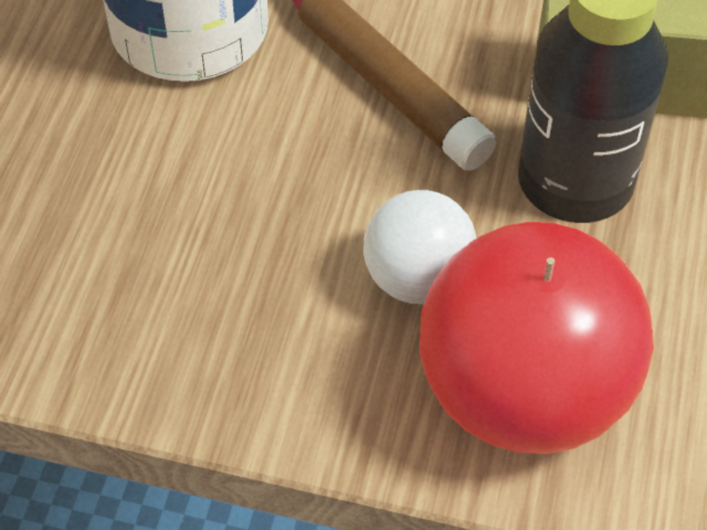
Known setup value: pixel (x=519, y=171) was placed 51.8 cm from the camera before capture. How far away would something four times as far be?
207.2 cm
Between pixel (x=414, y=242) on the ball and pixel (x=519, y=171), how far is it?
around 7.2 cm
